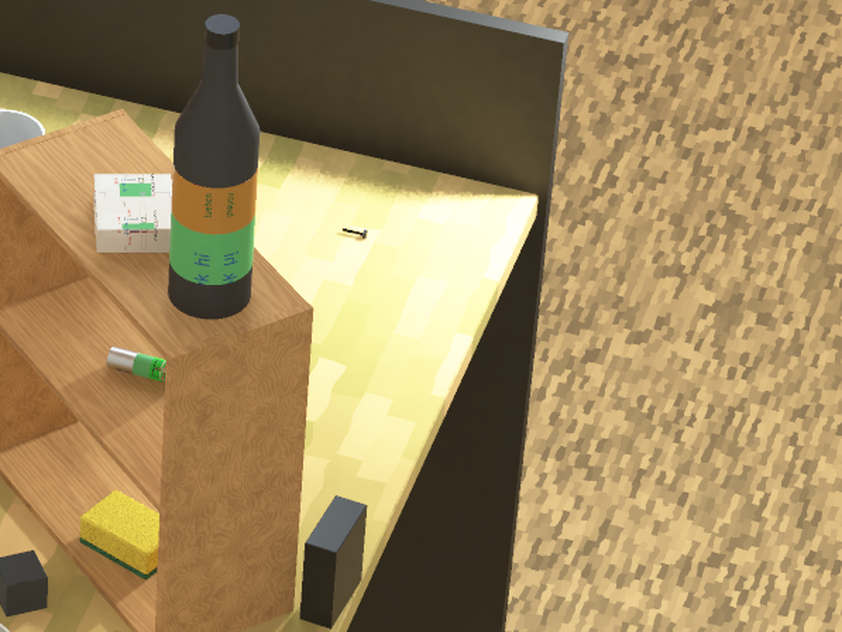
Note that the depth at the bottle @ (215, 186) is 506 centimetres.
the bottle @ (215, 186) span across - 9 centimetres
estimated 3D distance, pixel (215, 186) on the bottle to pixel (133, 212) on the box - 22 centimetres
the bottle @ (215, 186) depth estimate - 506 centimetres
